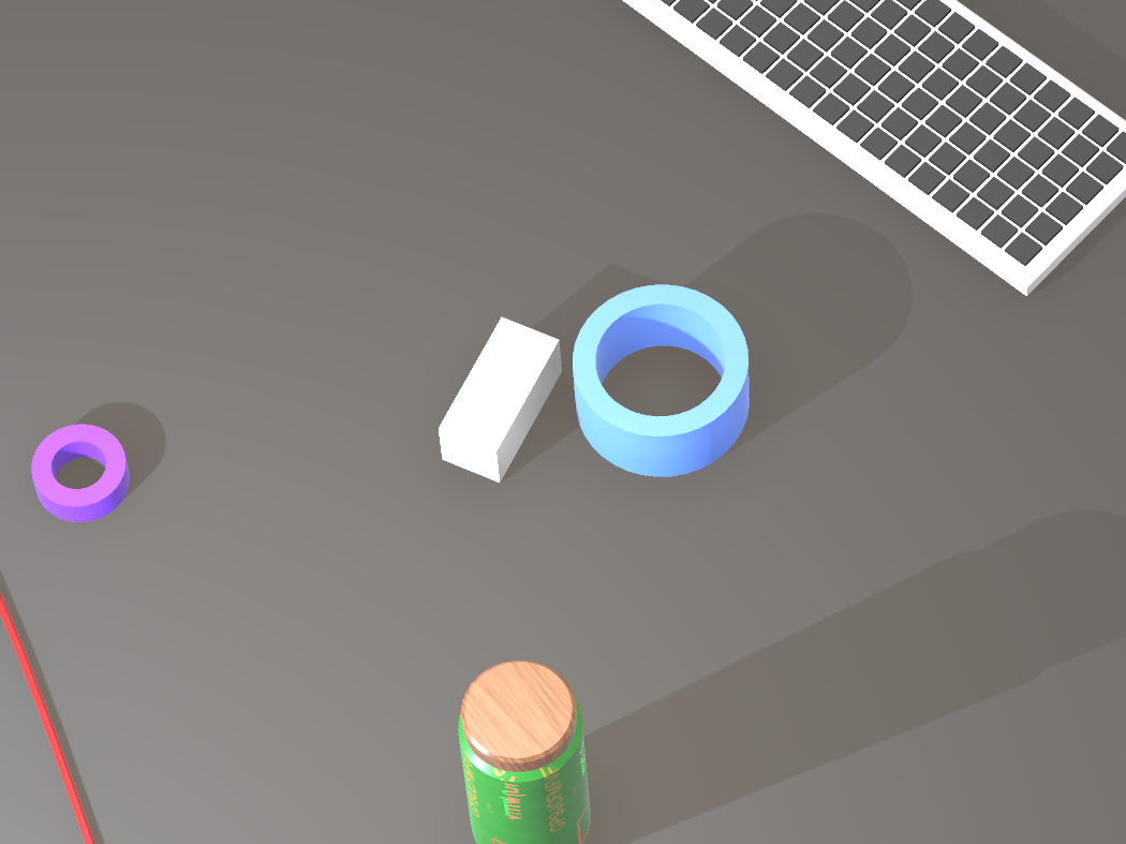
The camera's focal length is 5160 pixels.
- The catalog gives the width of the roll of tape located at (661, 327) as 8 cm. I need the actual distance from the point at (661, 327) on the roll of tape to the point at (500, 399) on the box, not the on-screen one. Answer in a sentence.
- Taking depth into account, the point at (661, 327) on the roll of tape and the point at (500, 399) on the box are 9 cm apart.
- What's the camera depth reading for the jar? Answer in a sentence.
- The z-distance from the camera to the jar is 220 cm.
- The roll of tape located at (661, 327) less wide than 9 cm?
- yes
